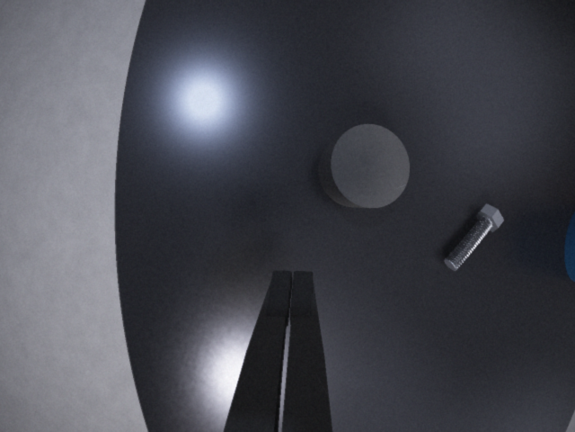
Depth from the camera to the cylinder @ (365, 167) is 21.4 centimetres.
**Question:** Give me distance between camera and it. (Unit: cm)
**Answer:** 21.4 centimetres.

